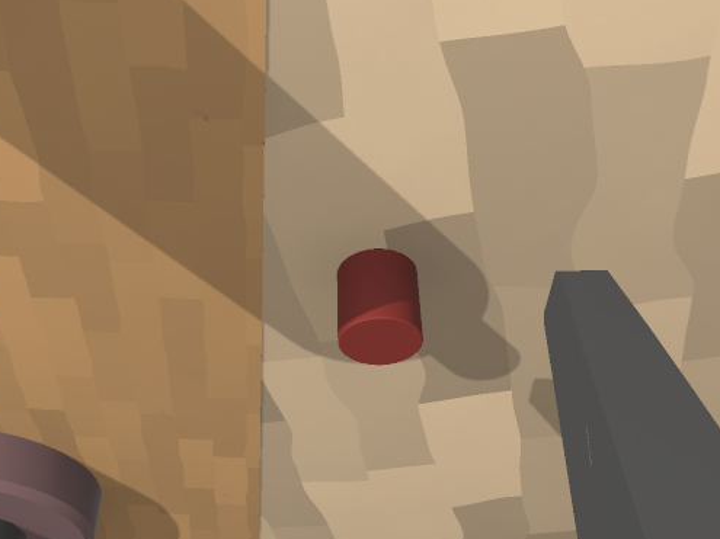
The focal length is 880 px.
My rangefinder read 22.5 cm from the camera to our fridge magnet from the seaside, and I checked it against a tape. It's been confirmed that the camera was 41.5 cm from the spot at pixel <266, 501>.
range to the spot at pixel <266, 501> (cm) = 41.5
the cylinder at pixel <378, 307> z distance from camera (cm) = 25.8
